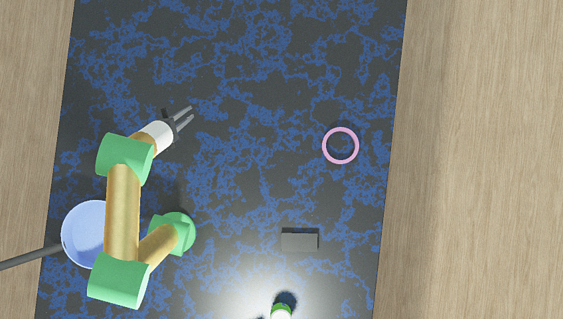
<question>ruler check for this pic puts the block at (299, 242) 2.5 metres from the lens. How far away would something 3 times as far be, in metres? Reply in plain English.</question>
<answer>That would be 7.5 metres.</answer>
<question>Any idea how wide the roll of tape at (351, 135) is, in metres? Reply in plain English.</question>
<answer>0.11 metres</answer>
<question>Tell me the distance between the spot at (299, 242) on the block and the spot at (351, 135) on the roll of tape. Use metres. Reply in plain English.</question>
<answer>0.35 metres</answer>
